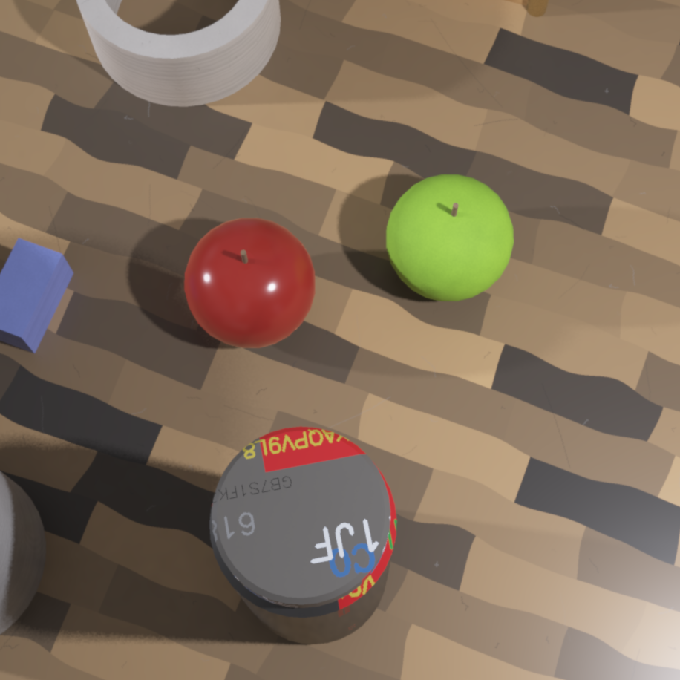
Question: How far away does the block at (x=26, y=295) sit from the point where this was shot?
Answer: 59 cm

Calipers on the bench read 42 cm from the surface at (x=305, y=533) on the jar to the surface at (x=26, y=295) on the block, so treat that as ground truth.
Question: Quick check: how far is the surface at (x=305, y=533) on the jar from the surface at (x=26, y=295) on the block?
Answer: 42 cm

